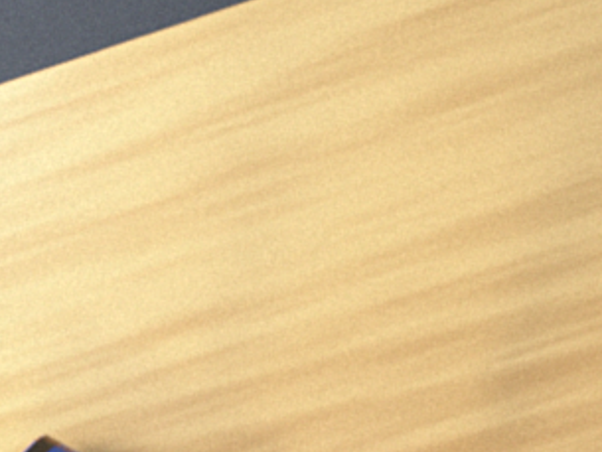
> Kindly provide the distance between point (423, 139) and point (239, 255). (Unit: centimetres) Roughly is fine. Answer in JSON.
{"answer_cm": 4}
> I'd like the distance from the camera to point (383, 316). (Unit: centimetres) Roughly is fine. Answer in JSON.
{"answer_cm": 18}
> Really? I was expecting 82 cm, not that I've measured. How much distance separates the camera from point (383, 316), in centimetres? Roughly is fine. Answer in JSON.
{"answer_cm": 18}
